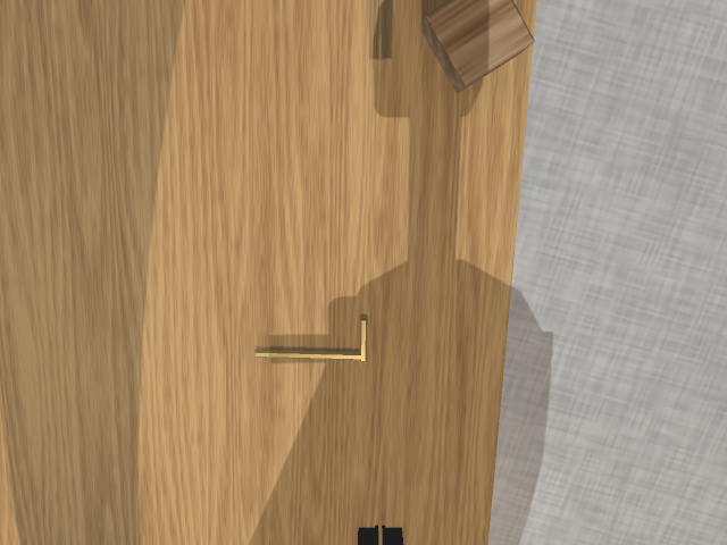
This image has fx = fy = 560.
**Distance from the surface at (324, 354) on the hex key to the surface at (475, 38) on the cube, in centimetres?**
16.4 centimeters

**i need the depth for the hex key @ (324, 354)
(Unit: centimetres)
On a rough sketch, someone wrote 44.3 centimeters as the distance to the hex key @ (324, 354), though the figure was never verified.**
28.8 centimeters

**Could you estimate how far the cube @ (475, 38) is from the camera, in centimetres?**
22.6 centimeters

